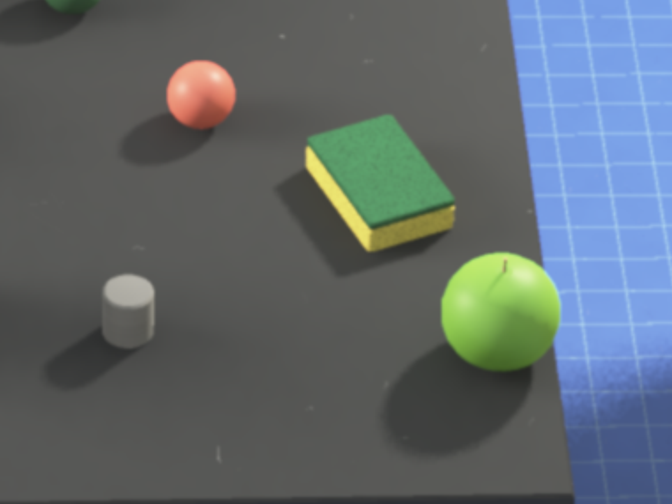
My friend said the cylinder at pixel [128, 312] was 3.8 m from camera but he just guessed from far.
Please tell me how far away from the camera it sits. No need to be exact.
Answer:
2.8 m from the camera.
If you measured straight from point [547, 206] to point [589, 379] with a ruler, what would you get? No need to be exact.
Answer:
The distance is about 0.2 m.
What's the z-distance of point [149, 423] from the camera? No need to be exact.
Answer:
It's 2.7 m away.
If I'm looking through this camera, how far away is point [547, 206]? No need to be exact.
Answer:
That's 3.8 m.
